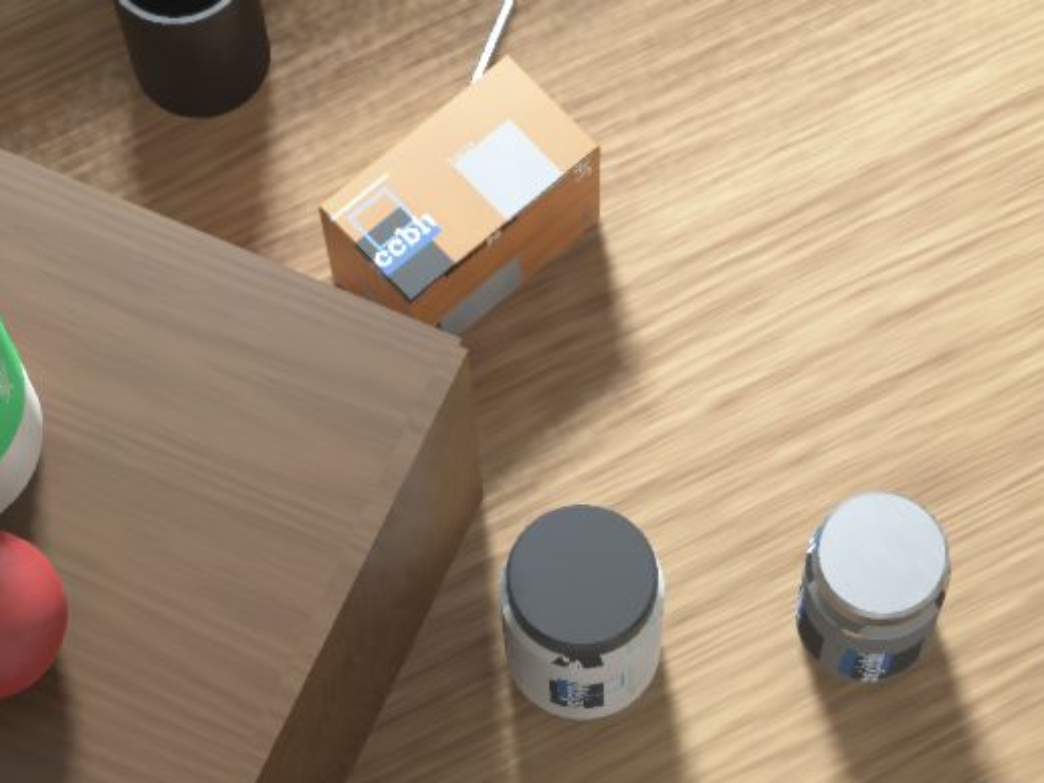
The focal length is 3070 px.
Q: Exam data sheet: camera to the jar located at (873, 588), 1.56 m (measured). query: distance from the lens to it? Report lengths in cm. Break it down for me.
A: Depth = 156.0 cm (as stated)
So the depth is 156.0 cm.
